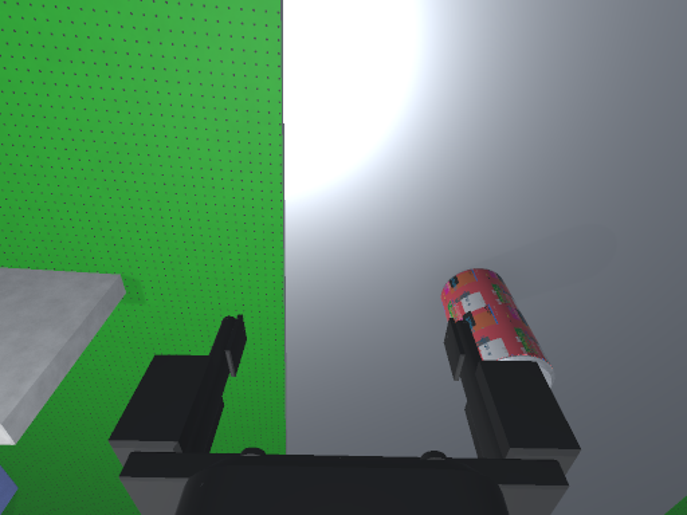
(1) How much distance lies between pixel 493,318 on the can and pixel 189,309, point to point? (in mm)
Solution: 1537mm
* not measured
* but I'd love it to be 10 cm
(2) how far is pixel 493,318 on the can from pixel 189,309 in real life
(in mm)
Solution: 1537mm
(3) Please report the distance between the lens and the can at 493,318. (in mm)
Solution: 328mm
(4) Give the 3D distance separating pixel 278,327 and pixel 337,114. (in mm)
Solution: 1488mm
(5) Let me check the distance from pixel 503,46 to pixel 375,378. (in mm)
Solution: 378mm
